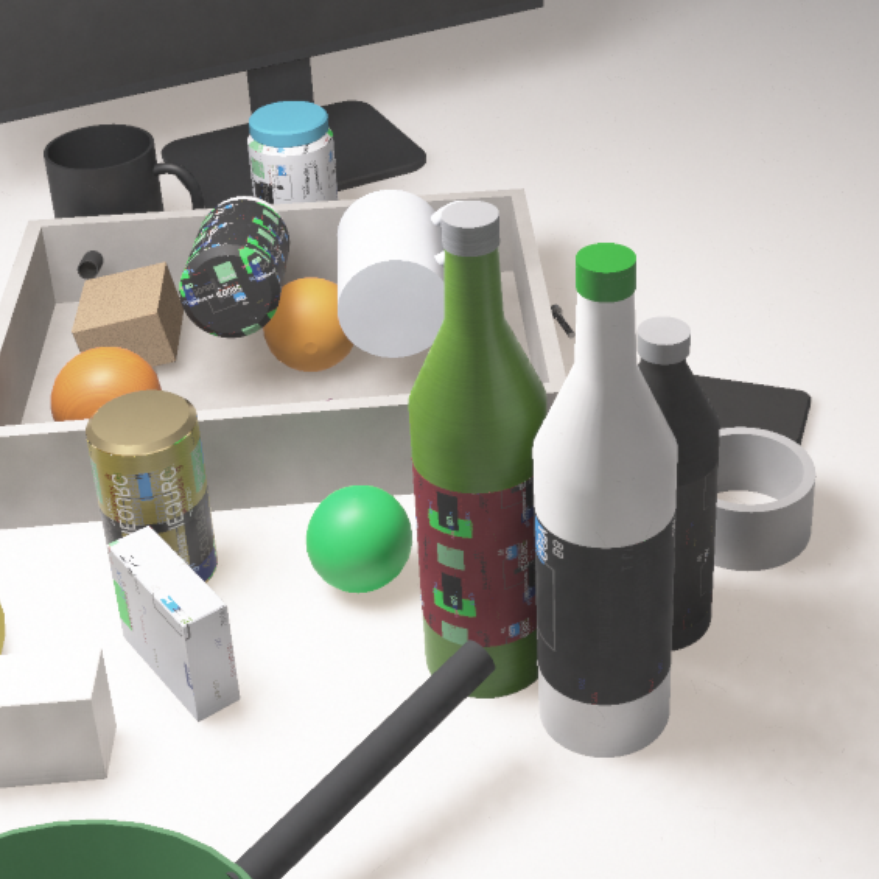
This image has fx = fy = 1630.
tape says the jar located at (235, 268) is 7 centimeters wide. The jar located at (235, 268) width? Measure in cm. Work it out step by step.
Actual size: about 7.0 cm (from the question)
There's nothing to calculate: the width is 7.0 cm.
